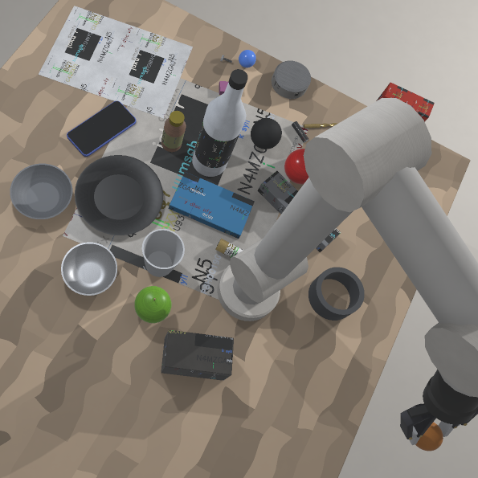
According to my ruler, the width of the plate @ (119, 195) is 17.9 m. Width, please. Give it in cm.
That 17.9 m doesn't fit this picture. I'd estimate 17.9 centimetres.

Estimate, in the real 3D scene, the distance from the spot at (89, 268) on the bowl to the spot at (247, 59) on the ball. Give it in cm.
60.2 centimetres

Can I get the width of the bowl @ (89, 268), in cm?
10.7 centimetres

